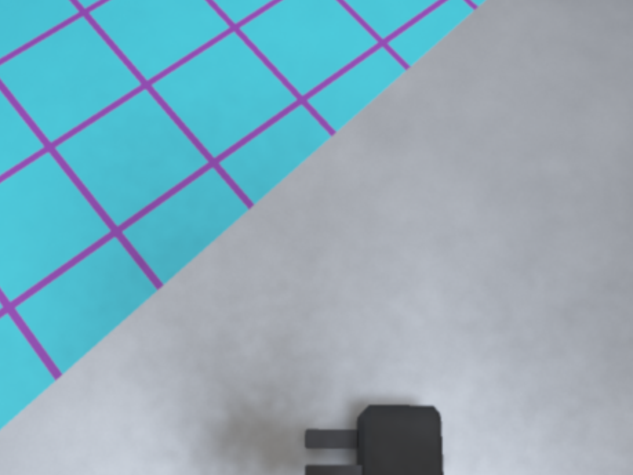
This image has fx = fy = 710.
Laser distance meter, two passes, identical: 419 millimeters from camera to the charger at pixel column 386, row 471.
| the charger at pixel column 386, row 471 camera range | 419 millimeters |
